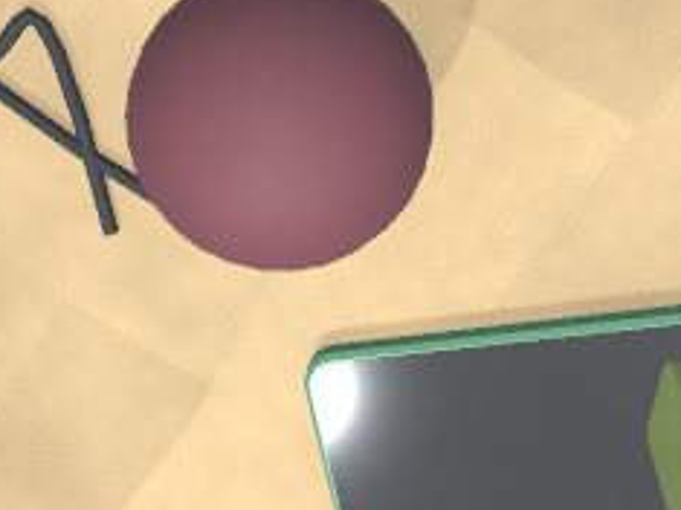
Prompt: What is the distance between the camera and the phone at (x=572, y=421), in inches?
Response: approximately 10.6 inches

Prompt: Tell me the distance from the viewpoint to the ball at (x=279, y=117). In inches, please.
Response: approximately 7.4 inches

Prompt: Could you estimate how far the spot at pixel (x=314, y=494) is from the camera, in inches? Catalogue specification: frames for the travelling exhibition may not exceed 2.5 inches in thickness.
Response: approximately 11.8 inches

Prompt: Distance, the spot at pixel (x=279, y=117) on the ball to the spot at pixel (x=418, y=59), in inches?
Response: approximately 1.5 inches

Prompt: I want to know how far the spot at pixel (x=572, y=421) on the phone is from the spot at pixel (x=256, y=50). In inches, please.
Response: approximately 5.3 inches

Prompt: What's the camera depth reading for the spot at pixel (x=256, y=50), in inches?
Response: approximately 7.5 inches

